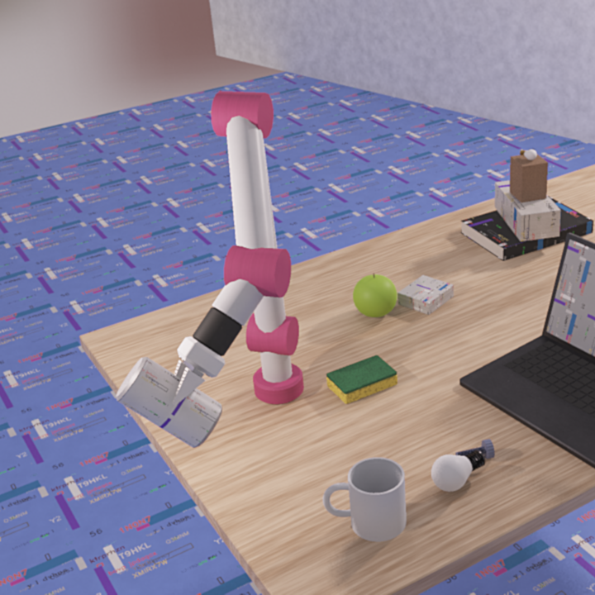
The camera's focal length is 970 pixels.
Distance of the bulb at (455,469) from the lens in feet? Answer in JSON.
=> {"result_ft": 4.5}
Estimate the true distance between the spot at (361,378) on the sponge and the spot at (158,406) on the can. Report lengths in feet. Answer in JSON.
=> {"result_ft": 1.6}
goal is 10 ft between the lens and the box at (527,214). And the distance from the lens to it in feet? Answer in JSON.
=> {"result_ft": 6.5}
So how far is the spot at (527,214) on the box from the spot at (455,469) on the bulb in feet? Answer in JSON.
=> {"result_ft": 2.5}
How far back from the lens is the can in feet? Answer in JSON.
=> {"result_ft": 4}
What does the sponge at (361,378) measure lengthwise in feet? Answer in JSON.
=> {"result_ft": 0.4}
